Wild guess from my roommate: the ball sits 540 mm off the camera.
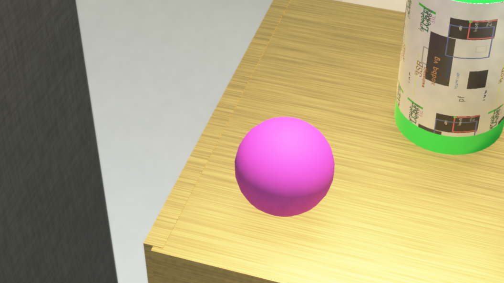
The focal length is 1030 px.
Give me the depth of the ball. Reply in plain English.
I'd say 559 mm.
